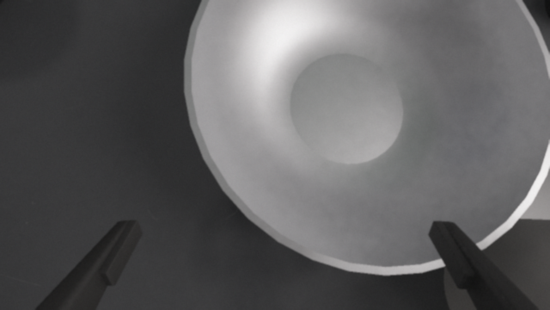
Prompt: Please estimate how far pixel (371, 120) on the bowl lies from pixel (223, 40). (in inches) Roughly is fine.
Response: Around 4 in.

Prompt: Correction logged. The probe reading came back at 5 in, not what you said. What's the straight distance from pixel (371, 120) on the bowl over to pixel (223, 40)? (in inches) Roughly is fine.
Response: From what you told me, 5 in.

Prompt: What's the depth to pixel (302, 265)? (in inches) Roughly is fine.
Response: The camera is 8 in from pixel (302, 265).

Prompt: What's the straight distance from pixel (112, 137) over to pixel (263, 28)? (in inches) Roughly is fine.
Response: 6 in

